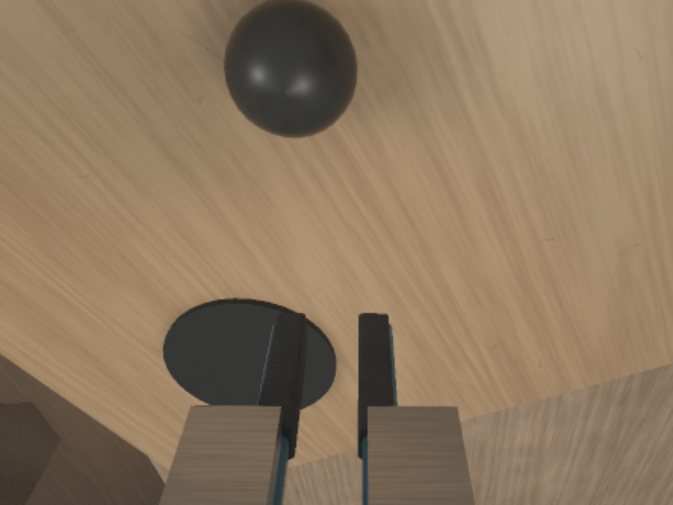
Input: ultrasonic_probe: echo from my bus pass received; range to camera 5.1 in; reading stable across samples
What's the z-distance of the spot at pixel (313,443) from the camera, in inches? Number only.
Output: 13.2
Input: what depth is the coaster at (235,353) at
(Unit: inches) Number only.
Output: 10.9
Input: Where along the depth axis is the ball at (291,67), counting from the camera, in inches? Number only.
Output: 5.5
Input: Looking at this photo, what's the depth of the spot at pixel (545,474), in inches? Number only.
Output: 13.7
